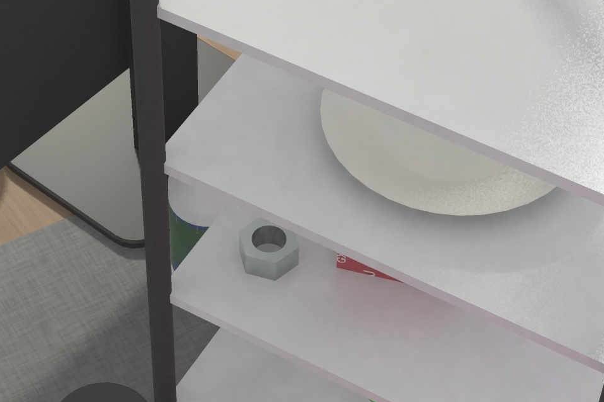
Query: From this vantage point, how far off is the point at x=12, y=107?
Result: I'd say 1.329 m.
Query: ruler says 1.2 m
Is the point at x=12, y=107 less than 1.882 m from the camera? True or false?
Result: true
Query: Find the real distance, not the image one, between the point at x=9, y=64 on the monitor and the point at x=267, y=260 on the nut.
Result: It comes to 0.224 m.
